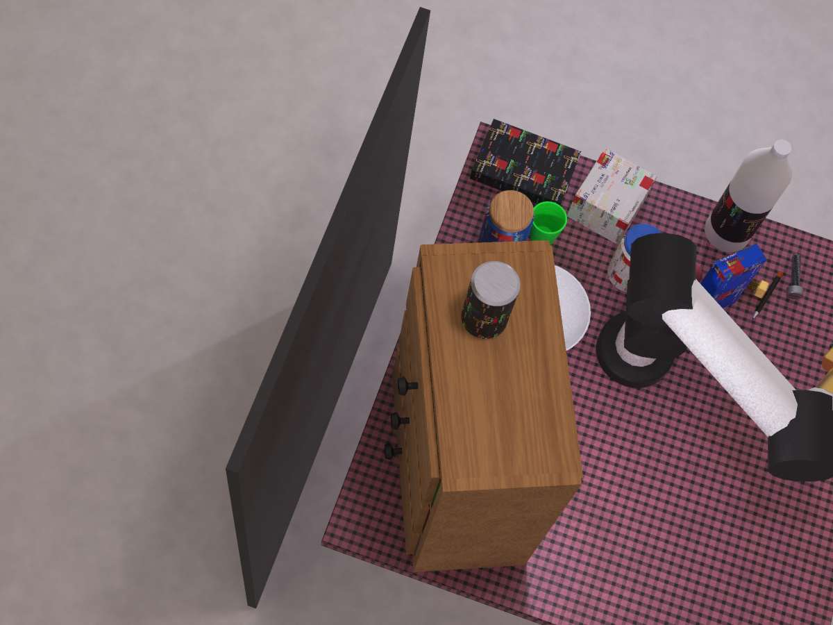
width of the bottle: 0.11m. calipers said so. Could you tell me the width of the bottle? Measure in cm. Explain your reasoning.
True size = 11.0 cm (your figure)
No estimate is needed, so the answer is 11.0 cm.
